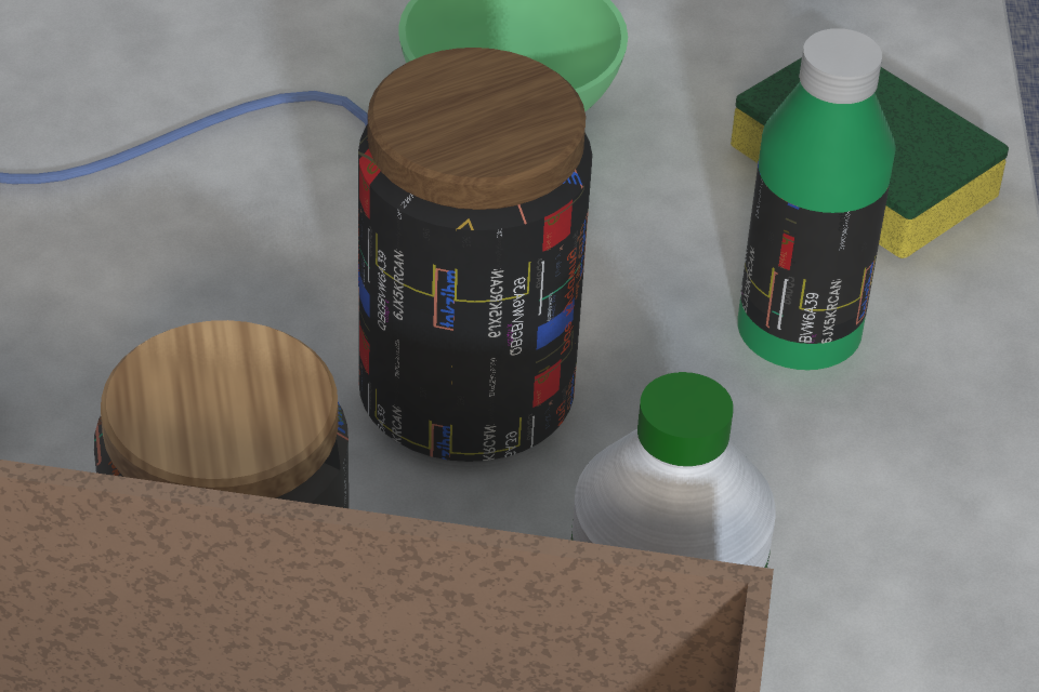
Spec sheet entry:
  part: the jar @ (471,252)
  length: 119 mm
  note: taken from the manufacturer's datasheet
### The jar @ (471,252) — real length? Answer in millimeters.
119 mm.

